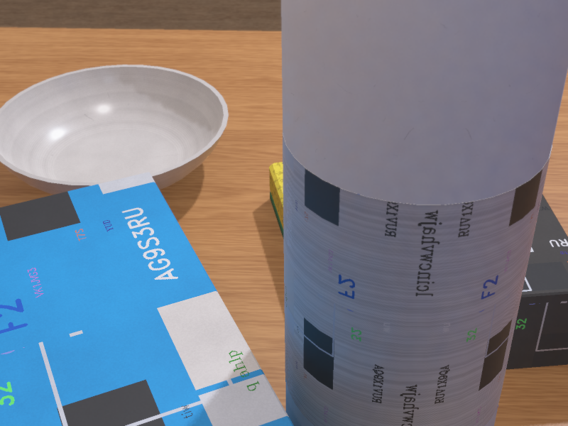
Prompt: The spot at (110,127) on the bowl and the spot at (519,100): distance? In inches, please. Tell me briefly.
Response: roughly 15in

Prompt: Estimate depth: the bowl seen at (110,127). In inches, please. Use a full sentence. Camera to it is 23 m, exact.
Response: I think there's been a mix-up: it looks like 23in, not 23 m.

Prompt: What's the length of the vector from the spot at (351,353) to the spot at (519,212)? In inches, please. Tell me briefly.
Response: Around 3in.

